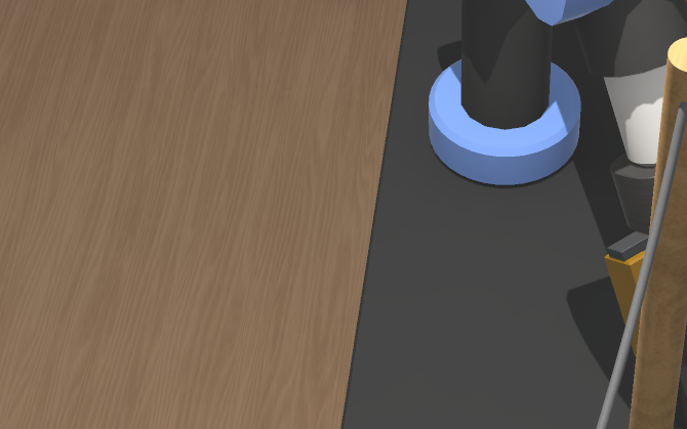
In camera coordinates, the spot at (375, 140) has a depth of 2.35 m.
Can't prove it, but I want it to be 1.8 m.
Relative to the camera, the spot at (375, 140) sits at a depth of 2.35 m.
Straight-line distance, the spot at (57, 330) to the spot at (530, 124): 0.89 m.
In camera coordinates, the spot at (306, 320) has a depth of 2.18 m.
